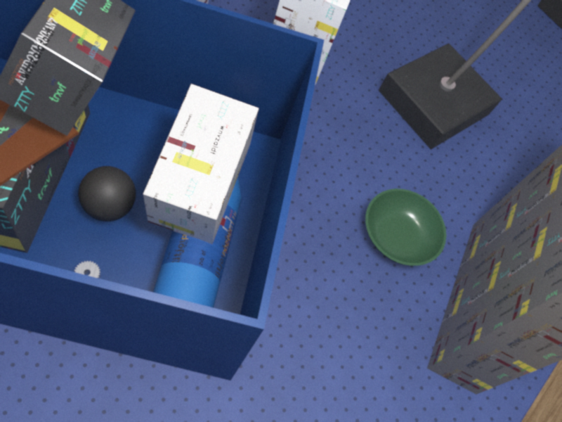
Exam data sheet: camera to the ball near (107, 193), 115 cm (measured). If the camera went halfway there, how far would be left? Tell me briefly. It works out to 57.5 cm.
